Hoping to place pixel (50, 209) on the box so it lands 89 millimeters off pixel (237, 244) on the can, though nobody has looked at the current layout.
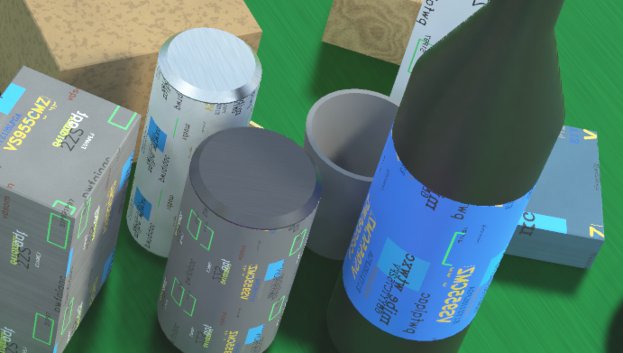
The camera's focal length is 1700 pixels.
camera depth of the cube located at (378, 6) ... 1048 millimeters
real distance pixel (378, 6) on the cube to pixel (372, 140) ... 123 millimeters
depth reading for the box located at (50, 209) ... 781 millimeters
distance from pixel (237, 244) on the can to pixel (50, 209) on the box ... 94 millimeters
